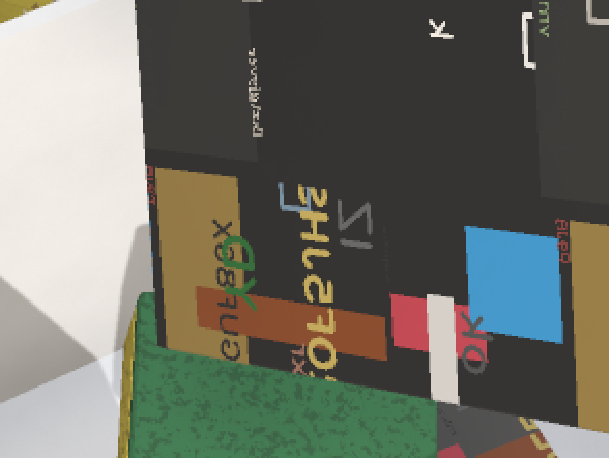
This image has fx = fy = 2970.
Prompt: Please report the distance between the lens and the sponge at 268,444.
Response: Estimated at 902mm.

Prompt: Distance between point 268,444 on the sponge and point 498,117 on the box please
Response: roughly 172mm

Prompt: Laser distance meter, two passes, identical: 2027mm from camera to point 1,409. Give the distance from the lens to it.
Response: The depth is 2027mm.

